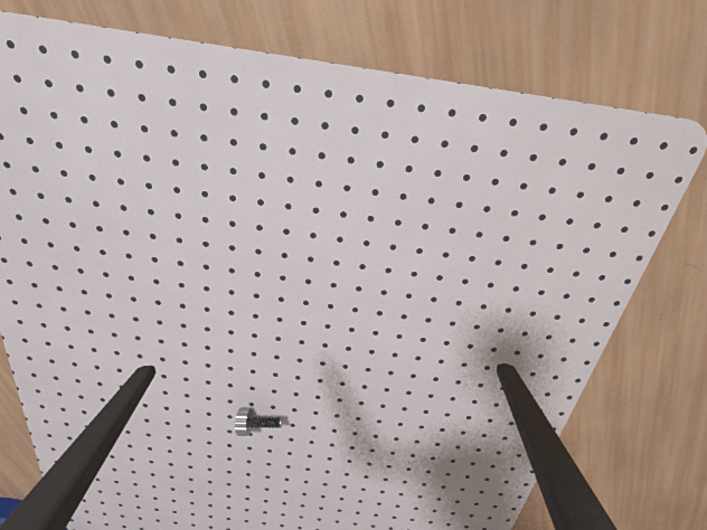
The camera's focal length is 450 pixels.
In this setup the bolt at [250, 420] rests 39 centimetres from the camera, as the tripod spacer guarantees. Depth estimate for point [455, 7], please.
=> 25 centimetres.
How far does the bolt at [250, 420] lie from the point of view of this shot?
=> 39 centimetres.
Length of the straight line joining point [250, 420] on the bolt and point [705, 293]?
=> 37 centimetres.
